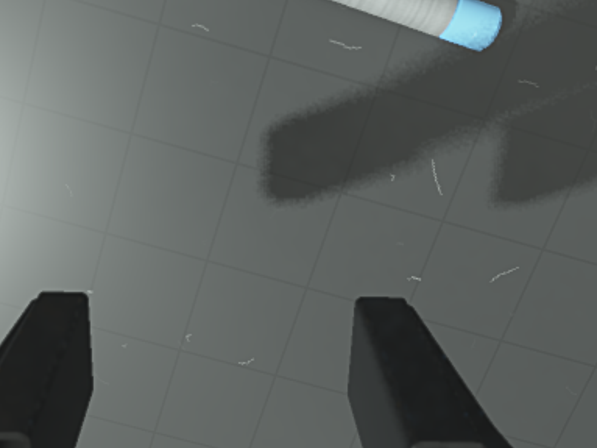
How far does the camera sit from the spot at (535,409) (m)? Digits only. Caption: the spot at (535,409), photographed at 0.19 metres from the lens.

0.19

